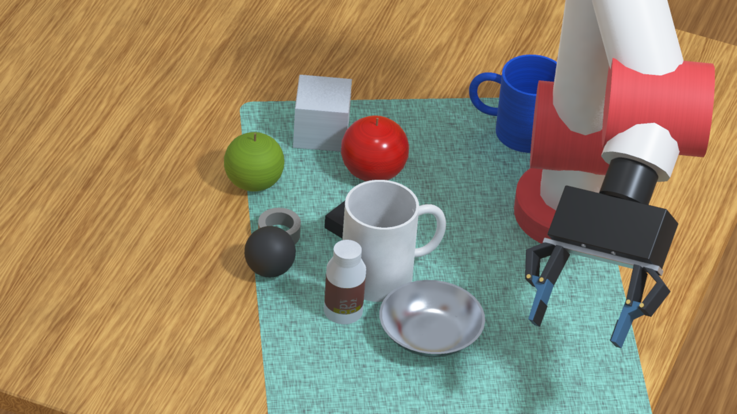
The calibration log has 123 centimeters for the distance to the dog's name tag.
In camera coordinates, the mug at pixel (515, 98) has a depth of 330 centimeters.
